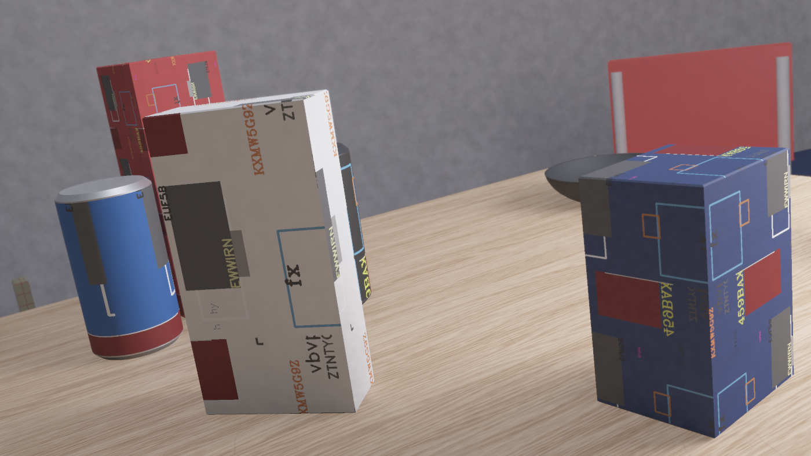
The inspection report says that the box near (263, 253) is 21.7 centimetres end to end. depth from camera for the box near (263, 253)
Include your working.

Physical span: about 21.7 cm, as given
Edge pixels: (234, 100), (284, 413)
Apparent span = sqrt((284 - 234)^2 + (413 - 100)^2) = 317 px
Focal length: about 820 px
Distance = focal length * physical span / apparent span = 820 * 21.7 / 317 = 56.1 cm
